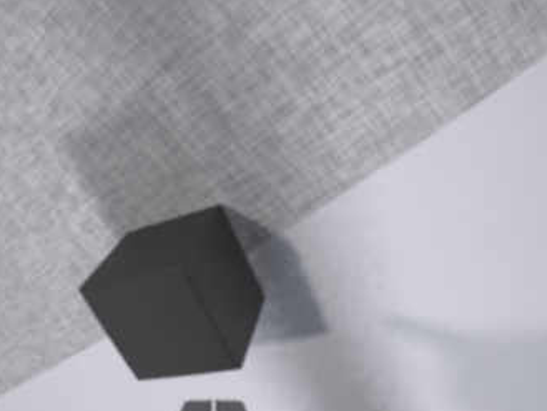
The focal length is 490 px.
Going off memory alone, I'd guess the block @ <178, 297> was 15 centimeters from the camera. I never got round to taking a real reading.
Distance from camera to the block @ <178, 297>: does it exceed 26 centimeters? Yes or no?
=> no
